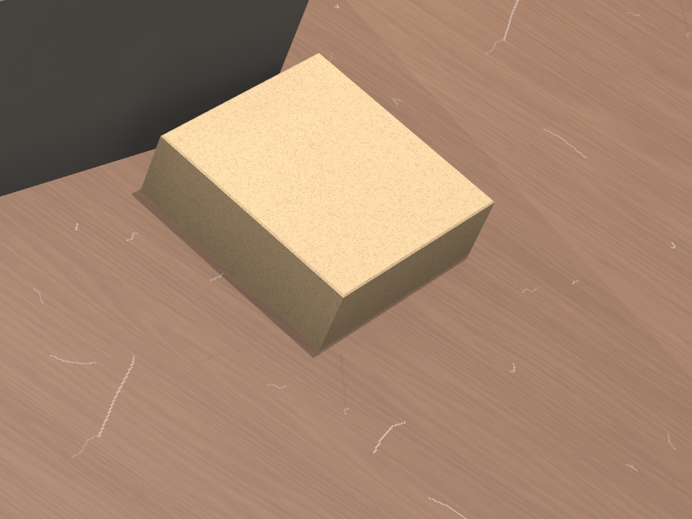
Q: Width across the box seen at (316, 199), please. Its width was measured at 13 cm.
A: 13 cm
